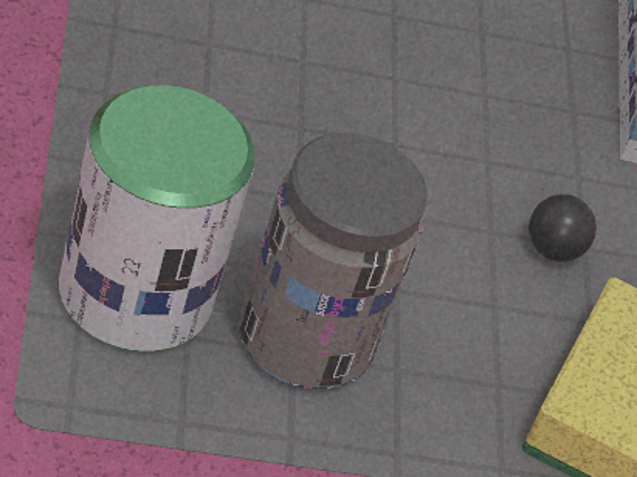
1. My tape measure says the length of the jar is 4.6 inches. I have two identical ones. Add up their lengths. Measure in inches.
9.2 inches
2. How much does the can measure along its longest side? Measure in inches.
About 4.7 inches
